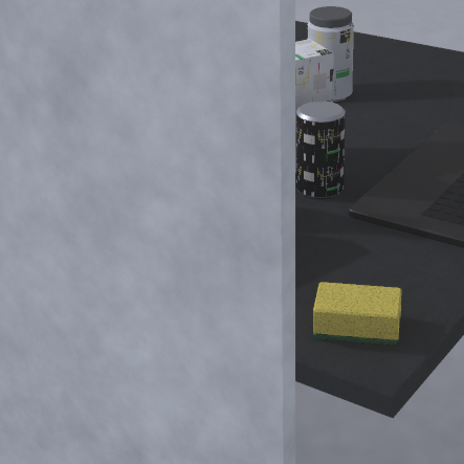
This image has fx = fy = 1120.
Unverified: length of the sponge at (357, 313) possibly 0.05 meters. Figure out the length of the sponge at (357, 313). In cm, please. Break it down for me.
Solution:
Depth ~ 122.2 cm
Endpoints: (313, 309), (399, 316)
Span in pixels = sqrt((399 - 313)**2 + (316 - 309)**2) = 86 px
True span = depth * span in pixels / focal length = 122.2 * 86 / 1120 = 9.4 cm
